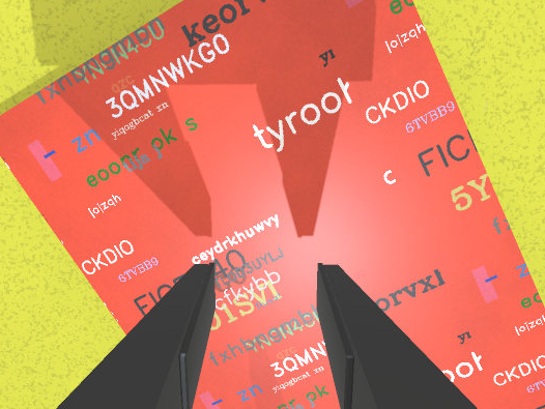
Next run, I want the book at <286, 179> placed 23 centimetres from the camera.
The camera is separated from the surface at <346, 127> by 13 centimetres.
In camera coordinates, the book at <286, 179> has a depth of 13 centimetres.
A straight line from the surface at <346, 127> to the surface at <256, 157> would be 3 centimetres long.
